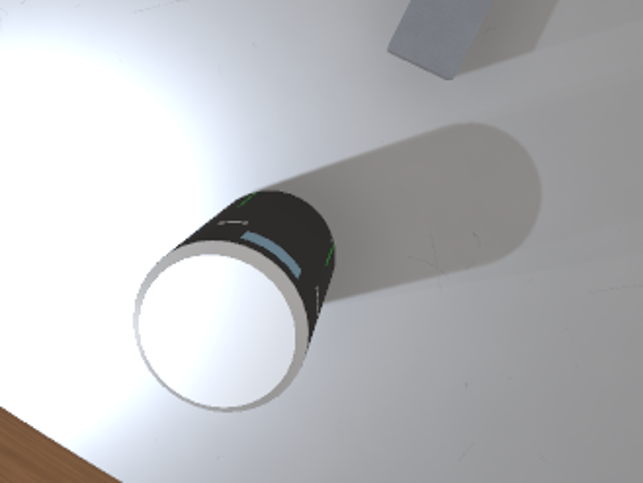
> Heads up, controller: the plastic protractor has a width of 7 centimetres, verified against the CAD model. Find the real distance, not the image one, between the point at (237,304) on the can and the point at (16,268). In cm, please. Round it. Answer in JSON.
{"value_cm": 20}
